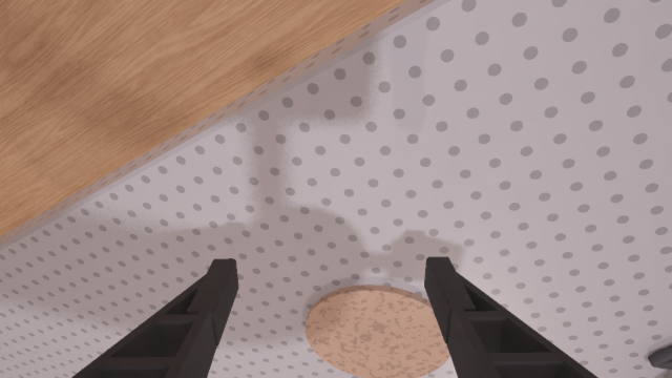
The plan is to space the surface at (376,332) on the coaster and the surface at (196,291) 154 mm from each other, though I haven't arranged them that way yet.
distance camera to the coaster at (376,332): 232 mm
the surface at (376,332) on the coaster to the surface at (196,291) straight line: 125 mm
